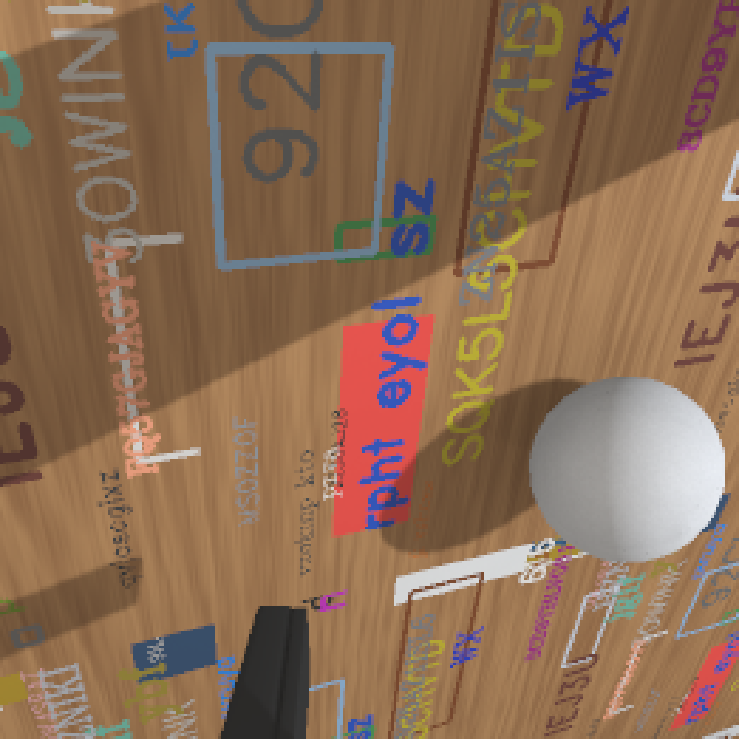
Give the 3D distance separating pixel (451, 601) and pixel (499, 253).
Roughly 105 millimeters in a straight line.
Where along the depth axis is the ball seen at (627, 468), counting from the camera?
Around 158 millimeters.
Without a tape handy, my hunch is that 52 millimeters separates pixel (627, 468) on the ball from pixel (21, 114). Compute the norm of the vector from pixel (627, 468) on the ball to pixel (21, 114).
About 125 millimeters, straight-line.
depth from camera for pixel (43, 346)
Looks like 134 millimeters.
